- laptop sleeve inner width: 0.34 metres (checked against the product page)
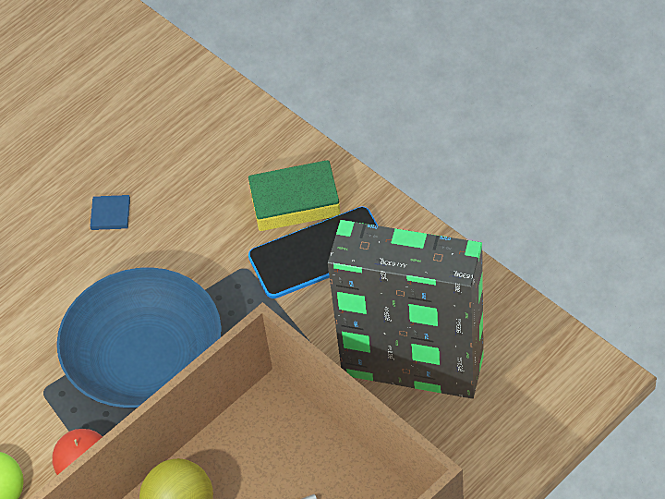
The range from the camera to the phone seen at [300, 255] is 2.23 metres.
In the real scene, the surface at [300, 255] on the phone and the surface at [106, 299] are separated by 0.24 metres, point to point.
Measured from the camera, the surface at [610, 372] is 2.12 metres away.
